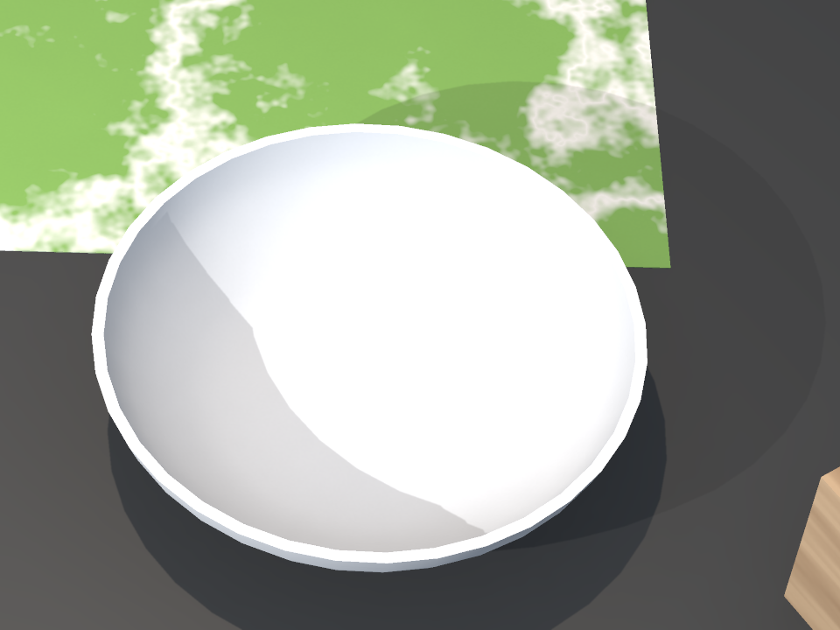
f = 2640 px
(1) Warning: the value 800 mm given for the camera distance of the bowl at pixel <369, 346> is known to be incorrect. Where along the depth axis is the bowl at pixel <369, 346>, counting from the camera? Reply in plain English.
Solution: It's 692 mm away.
